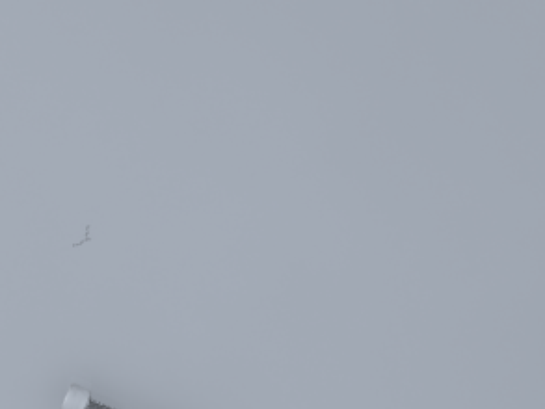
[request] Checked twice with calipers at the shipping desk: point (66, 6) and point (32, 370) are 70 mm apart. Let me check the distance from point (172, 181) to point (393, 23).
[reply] 54 mm.
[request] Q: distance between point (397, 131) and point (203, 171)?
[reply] 38 mm.
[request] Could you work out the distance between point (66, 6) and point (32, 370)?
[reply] 70 mm.
